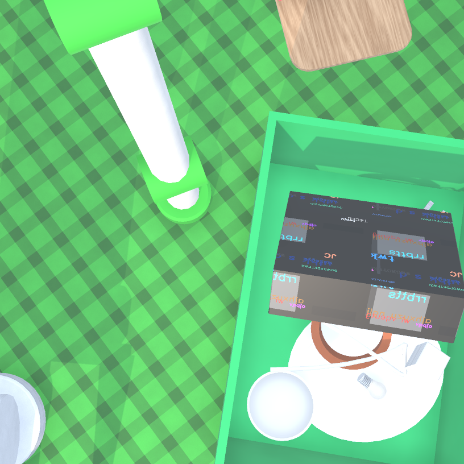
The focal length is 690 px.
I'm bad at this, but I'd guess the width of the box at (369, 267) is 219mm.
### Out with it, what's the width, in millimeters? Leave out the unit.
192

